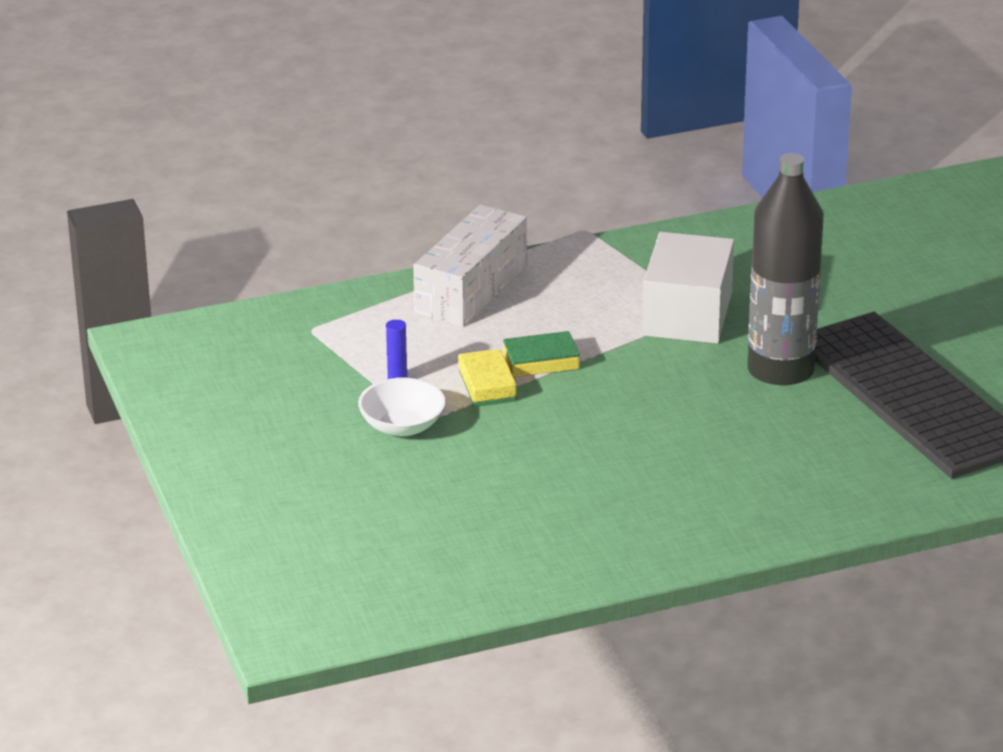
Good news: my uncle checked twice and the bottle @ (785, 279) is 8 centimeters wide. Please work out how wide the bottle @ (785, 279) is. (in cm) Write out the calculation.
True span: about 8.0 cm, as given
So the width is 8.0 cm.
